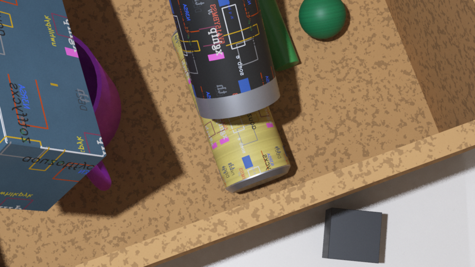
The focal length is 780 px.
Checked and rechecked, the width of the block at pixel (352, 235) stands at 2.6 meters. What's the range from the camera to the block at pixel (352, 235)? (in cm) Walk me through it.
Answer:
2.6 meters can't be right, so I'll go by the picture.
Physical size ≈ 4.3 cm
Endpoints: (324, 232), (380, 237)
Size in pixels = √((380 - 324)² + (237 - 232)²) = 56 px
Distance from the camera = focal length × physical size / size in pixels = 780 × 4.3 / 56 = 59.9 cm
